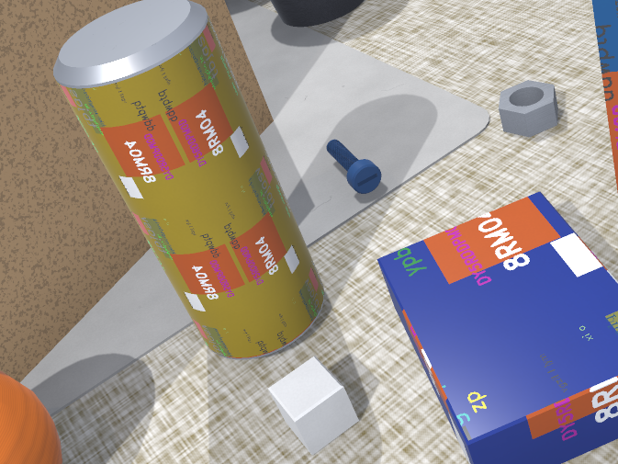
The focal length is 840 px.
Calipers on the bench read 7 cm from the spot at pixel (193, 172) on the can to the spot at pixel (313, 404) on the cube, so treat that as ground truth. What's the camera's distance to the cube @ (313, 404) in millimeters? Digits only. 229
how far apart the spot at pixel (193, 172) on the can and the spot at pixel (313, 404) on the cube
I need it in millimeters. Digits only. 70
